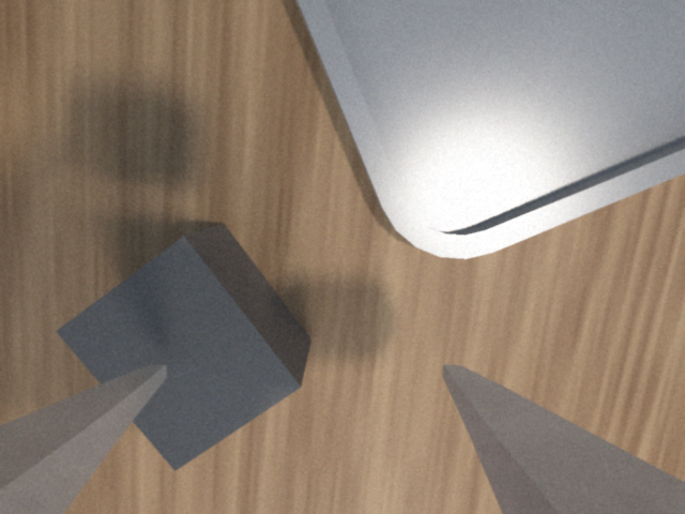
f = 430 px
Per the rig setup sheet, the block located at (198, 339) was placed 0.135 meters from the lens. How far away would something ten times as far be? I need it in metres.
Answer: That comes to 1.35 meters.
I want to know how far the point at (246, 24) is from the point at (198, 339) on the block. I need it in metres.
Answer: Measured in 3D, the distance from the point at (198, 339) on the block to the point at (246, 24) is 0.114 meters.
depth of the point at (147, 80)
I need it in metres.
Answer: The depth of the point at (147, 80) is 0.162 meters.
